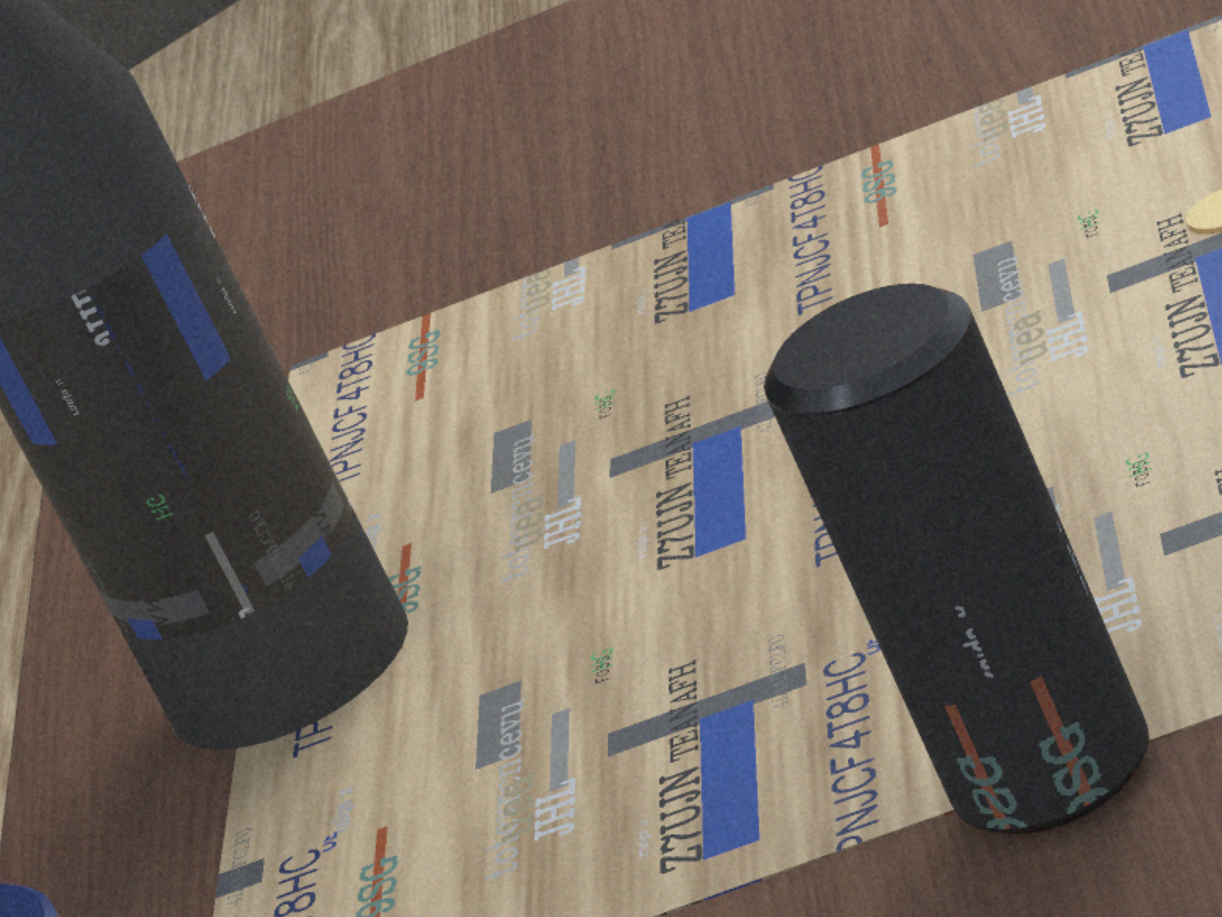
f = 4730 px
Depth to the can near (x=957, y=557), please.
112.7 centimeters

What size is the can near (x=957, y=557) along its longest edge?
14 centimeters

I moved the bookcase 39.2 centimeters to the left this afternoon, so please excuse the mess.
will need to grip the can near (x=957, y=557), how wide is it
5.2 centimeters

